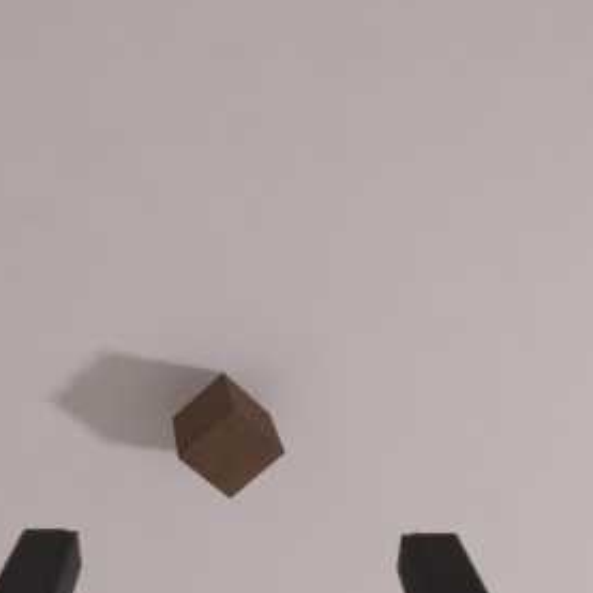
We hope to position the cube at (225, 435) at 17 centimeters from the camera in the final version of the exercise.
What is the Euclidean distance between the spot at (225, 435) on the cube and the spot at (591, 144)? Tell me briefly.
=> Roughly 19 centimeters.
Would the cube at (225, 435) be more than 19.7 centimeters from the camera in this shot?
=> yes
